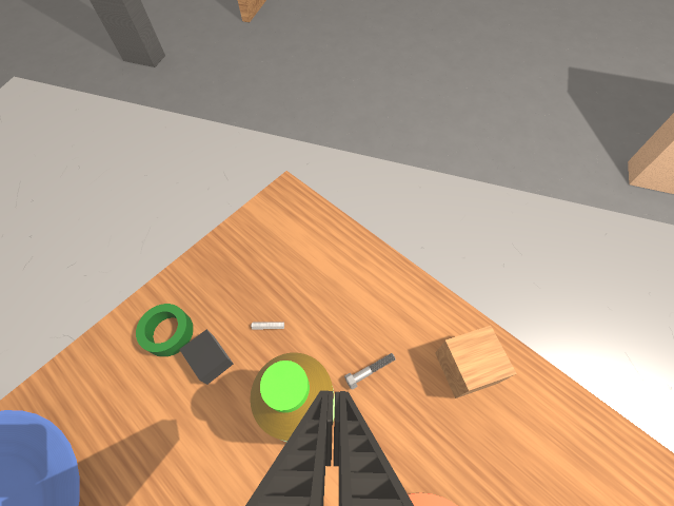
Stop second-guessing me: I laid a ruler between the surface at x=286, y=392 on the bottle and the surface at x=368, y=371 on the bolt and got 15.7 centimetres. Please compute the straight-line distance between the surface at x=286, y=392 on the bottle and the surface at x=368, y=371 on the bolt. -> 15.7 centimetres, as you mentioned.
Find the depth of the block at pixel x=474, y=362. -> The depth is 37.6 centimetres.
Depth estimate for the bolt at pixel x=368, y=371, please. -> 41.3 centimetres.
